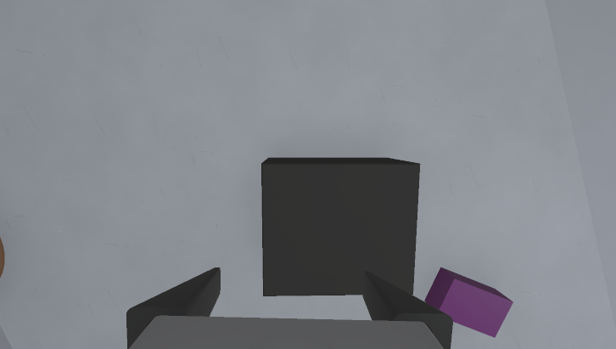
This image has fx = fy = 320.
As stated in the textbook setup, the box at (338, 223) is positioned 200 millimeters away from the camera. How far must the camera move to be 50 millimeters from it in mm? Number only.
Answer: 150
